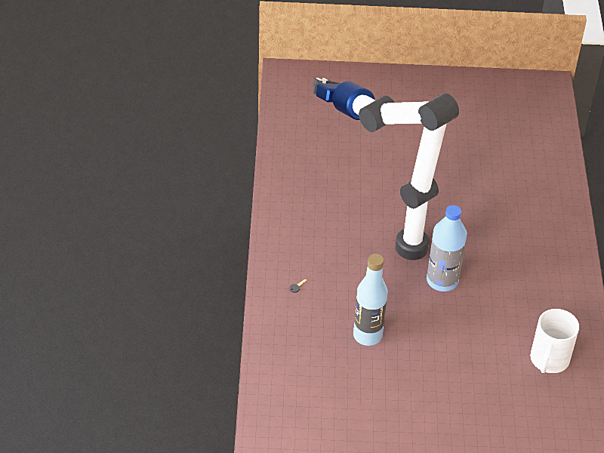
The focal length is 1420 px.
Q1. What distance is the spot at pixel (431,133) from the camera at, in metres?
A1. approx. 2.77 m

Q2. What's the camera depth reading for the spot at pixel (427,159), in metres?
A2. approx. 2.83 m

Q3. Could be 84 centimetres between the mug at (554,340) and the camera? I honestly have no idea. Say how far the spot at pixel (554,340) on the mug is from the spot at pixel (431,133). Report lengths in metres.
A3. approx. 0.47 m

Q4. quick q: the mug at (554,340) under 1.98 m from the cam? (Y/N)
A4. N

